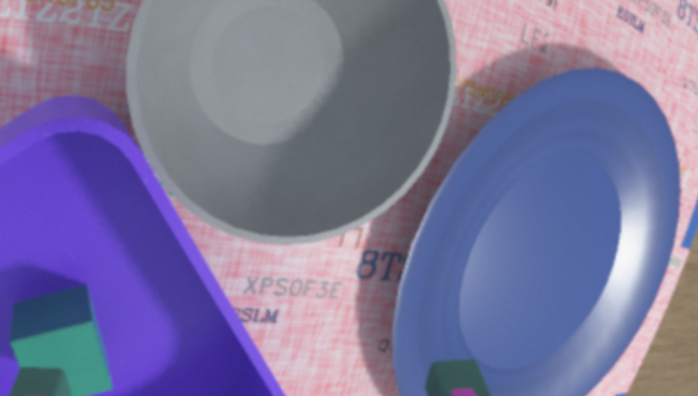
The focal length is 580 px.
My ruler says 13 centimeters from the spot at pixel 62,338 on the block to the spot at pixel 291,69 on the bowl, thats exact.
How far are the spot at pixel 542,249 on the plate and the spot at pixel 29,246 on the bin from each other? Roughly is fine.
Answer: 26 centimeters
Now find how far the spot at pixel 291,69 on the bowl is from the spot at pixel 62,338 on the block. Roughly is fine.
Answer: 13 centimeters
